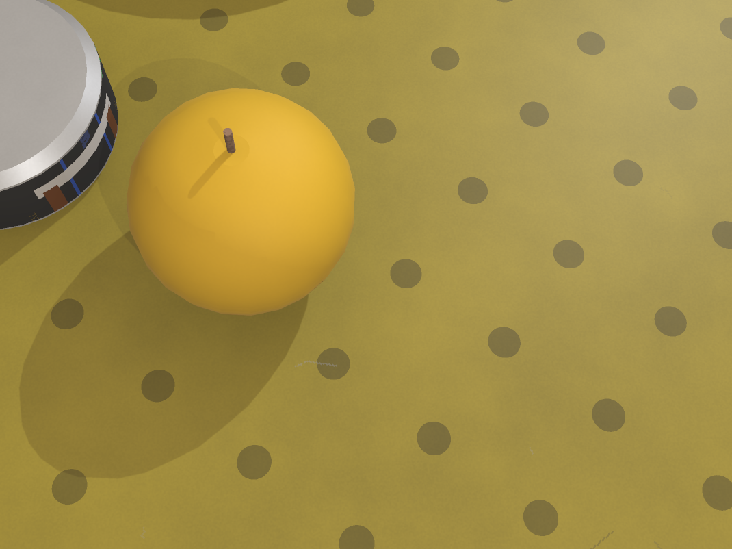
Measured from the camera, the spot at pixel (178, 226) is 268 millimetres away.
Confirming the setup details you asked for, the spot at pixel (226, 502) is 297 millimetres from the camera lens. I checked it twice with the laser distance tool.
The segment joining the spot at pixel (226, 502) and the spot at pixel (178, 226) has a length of 93 millimetres.
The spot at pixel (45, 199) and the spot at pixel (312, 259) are 106 millimetres apart.
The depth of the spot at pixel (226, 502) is 297 millimetres.
